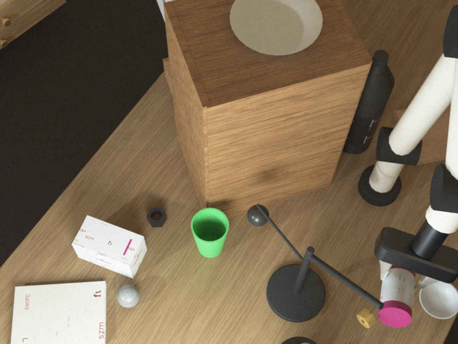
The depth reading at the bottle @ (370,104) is 136 centimetres.
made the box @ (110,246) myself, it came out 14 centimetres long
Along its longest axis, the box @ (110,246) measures 14 centimetres.
